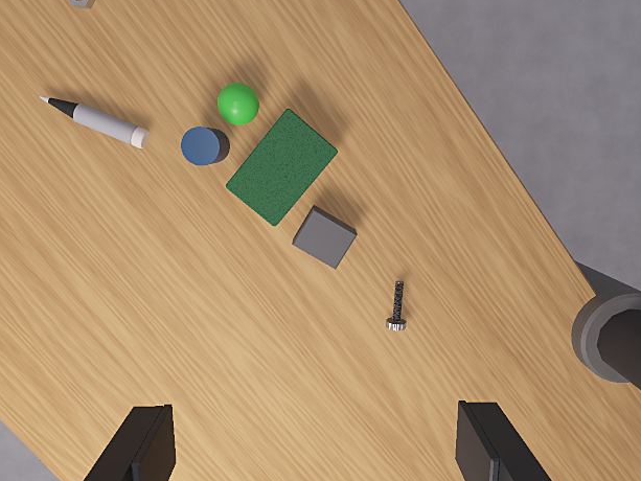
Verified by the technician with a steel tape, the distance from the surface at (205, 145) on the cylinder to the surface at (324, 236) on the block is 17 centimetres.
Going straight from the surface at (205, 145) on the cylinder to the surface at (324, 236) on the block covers 17 centimetres.
